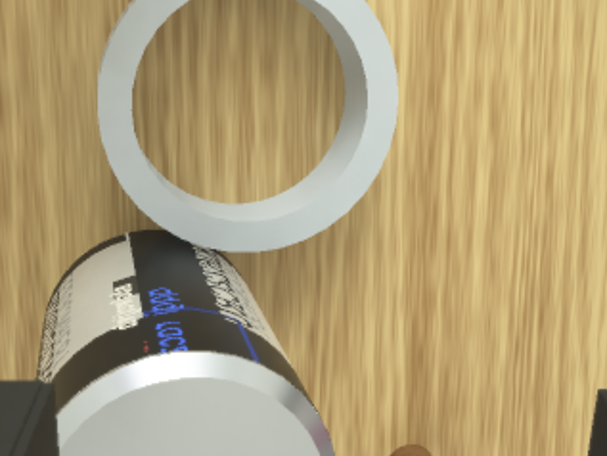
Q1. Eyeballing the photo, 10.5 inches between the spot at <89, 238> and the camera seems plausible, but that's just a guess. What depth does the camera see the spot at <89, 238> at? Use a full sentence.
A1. Relative to the camera, the spot at <89, 238> sits at a depth of 10.9 inches.

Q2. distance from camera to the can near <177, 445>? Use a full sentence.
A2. The camera depth at the can near <177, 445> is 7.3 inches.

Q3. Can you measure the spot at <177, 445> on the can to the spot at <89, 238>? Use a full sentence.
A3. Between the spot at <177, 445> on the can and the spot at <89, 238>, the distance is 4.4 inches.

